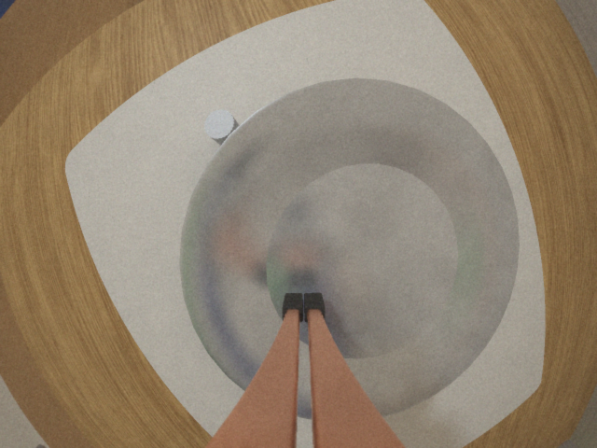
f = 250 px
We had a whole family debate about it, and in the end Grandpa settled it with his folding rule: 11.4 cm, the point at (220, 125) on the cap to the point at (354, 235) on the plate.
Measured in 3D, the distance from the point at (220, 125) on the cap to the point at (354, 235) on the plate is 11.4 cm.
